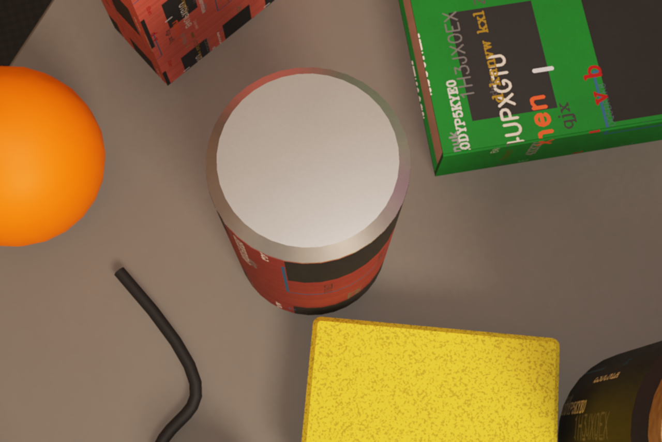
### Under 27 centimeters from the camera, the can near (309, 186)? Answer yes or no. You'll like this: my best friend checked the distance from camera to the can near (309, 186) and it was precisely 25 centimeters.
yes

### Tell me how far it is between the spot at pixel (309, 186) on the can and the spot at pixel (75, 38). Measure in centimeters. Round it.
Taking depth into account, the spot at pixel (309, 186) on the can and the spot at pixel (75, 38) are 18 centimeters apart.

